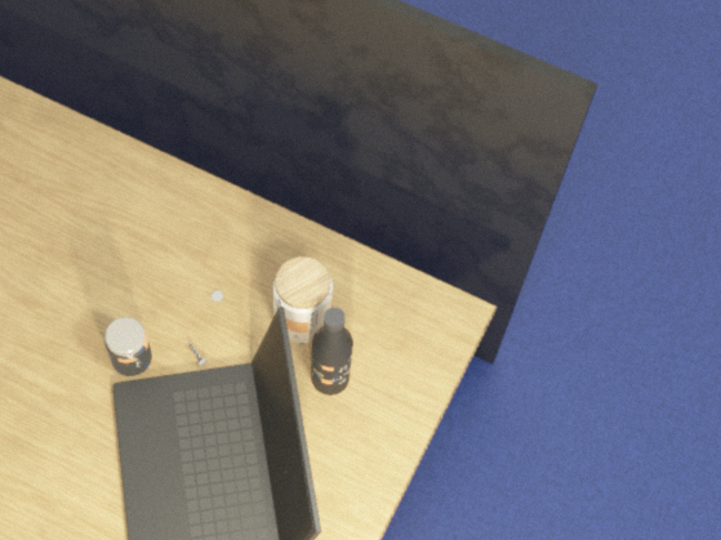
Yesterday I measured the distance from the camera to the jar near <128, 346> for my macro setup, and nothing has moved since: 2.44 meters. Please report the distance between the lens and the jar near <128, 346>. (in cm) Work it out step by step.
Distance ≈ 244.0 cm (given)
Answer: 244.0 cm
